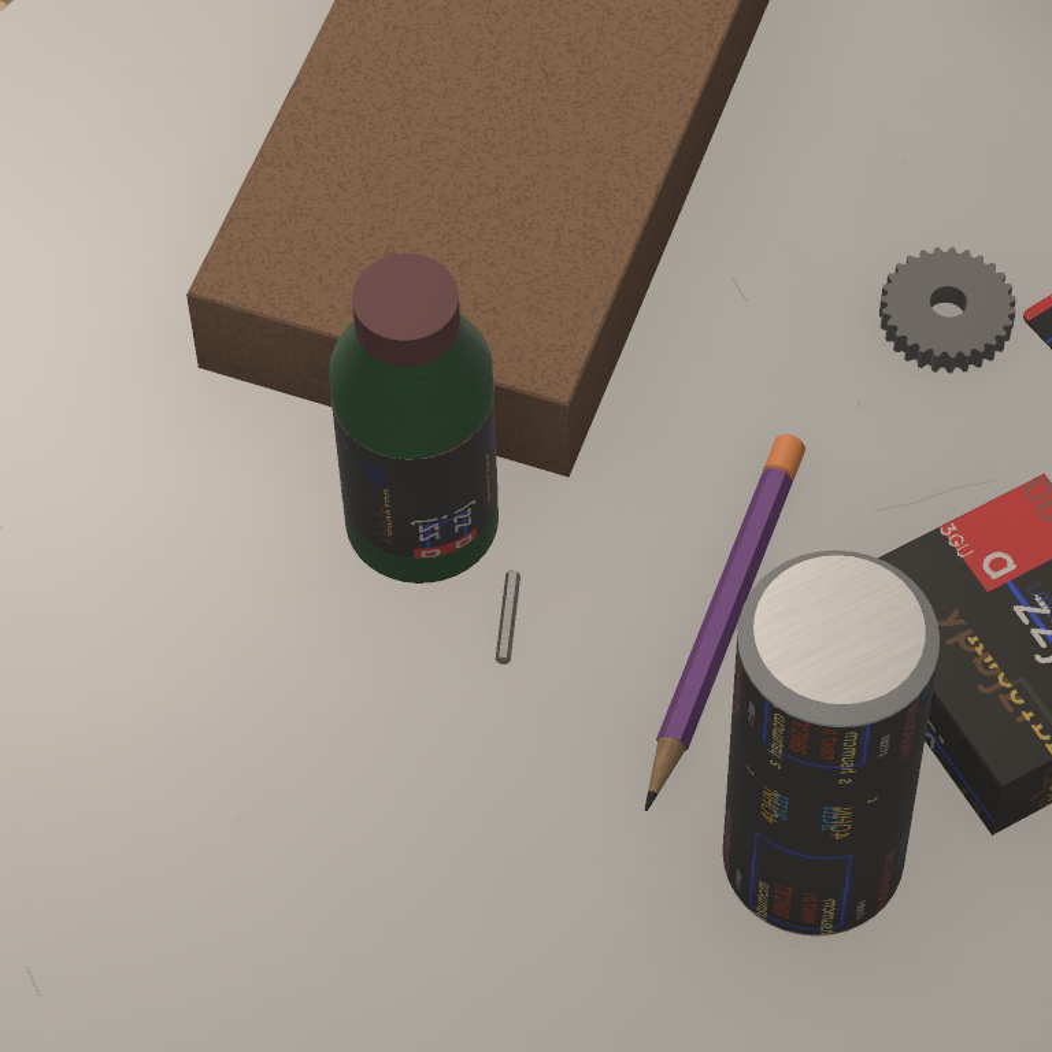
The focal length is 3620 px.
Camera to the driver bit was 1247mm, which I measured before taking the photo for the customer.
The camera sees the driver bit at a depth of 1247mm.
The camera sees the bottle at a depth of 1177mm.
